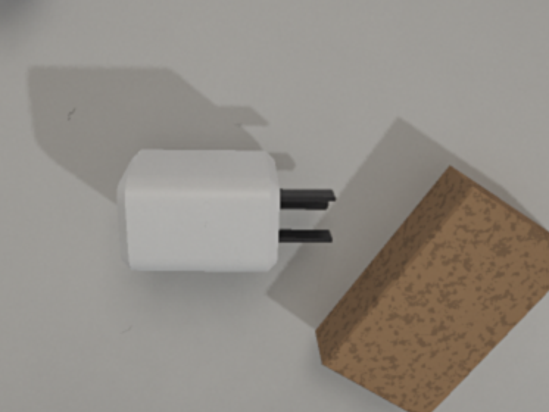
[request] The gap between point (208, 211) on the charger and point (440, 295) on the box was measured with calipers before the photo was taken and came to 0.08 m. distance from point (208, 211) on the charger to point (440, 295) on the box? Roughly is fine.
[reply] From what you told me, 0.08 m.
